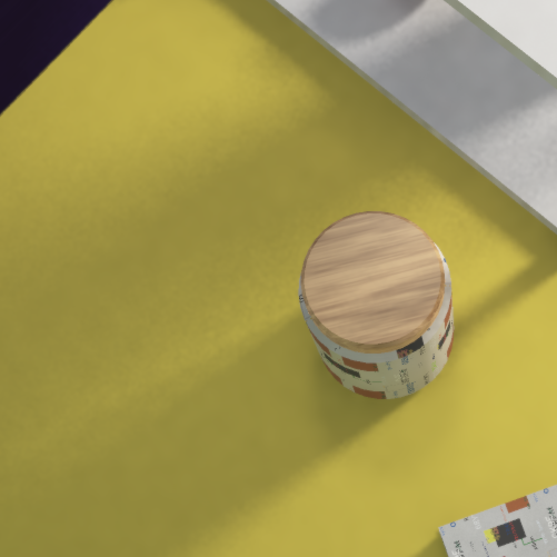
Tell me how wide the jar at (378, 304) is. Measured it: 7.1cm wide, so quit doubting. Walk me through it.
Actual size = 7.1 cm (from the question)
Answer: 7.1 cm
